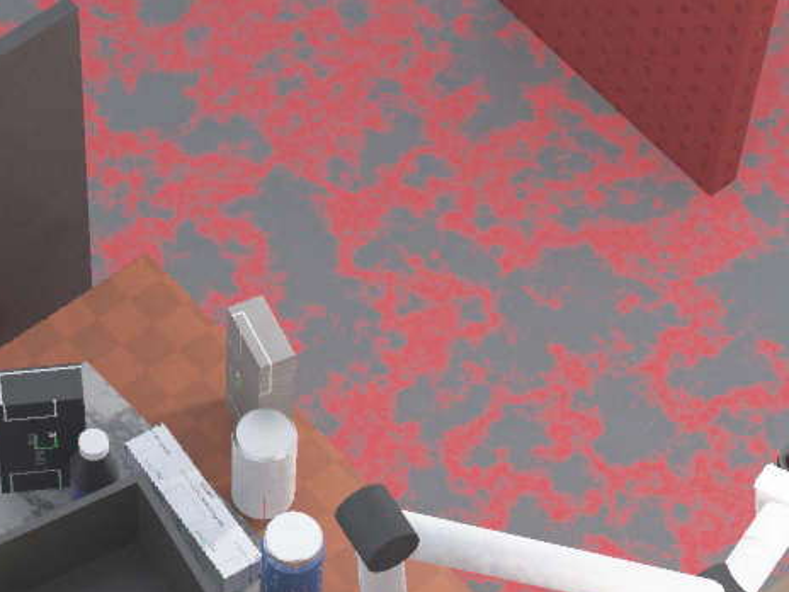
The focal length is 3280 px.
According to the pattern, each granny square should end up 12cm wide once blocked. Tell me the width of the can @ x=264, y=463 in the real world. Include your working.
Depth ≈ 335.1 cm
Endpoints: (231, 462), (294, 465)
Apparent span = √((294 - 231)² + (465 - 462)²) = 63 px
Physical span = depth × apparent span / focal length = 335.1 × 63 / 3280 = 6.4 cm
